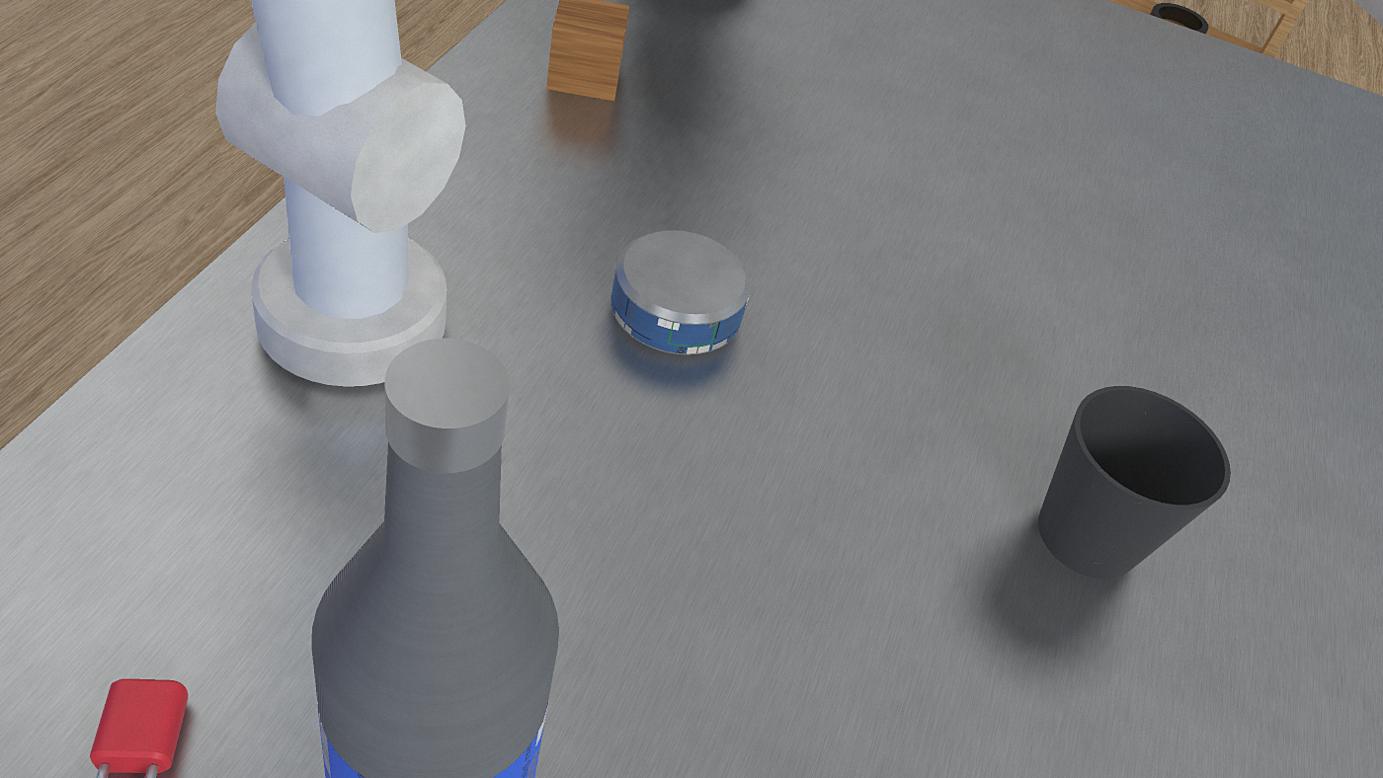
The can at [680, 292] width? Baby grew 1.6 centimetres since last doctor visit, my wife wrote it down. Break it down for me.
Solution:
Distance from the camera ~ 72.9 cm
Edges: (614, 279), (746, 305)
Span in pixels = sqrt((746 - 614)**2 + (305 - 279)**2) = 135 px
Focal length ~ 1190 px
Physical span = distance from the camera * span in pixels / focal length = 72.9 * 135 / 1190 = 8.3 cm
